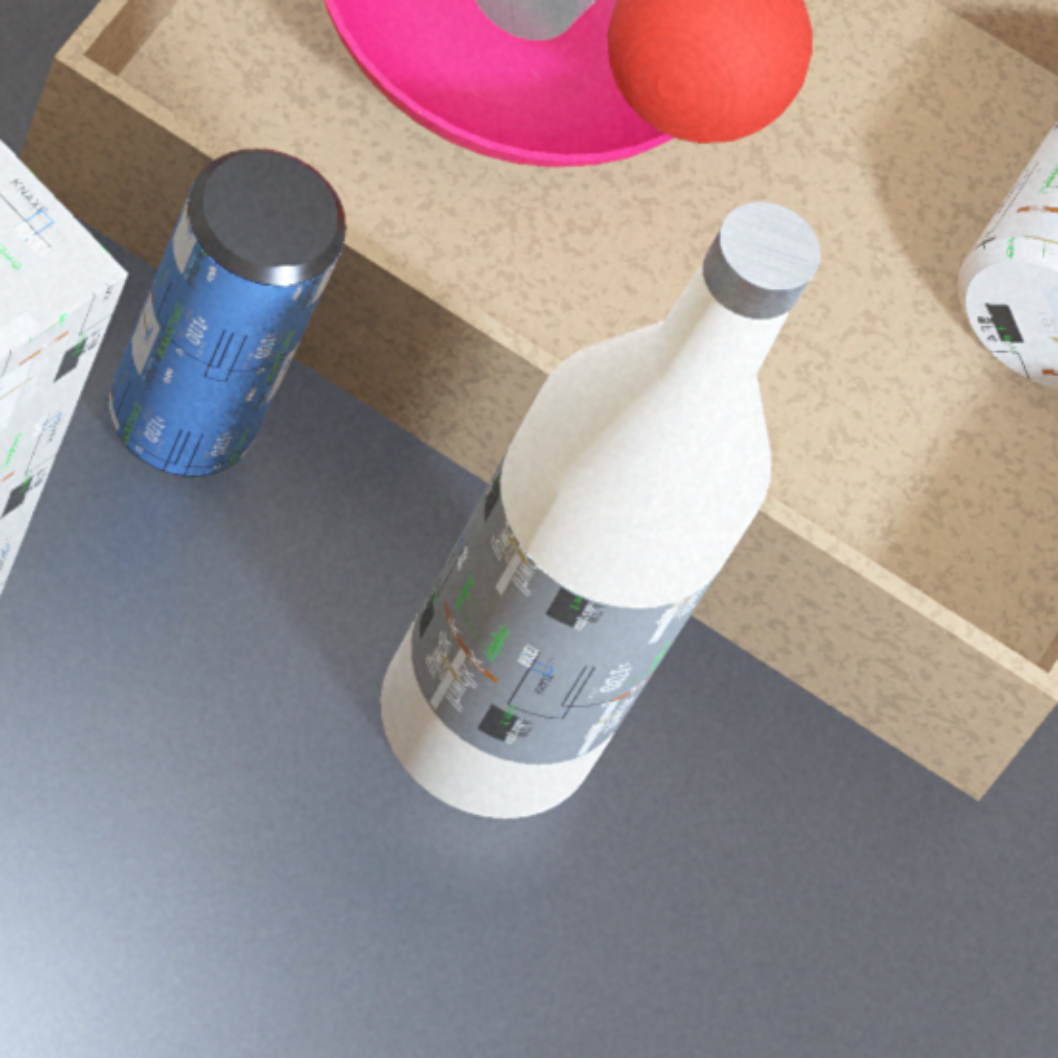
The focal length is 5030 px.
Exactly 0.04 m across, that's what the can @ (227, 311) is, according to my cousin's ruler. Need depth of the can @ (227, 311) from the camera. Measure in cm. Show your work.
Physical size = 4.0 cm (from the question)
Edges: (154, 283), (298, 342)
Apparent size = √((298 - 154)² + (342 - 283)²) = 156 px
Depth = focal length × physical size / apparent size = 5030 × 4.0 / 156 = 129.0 cm
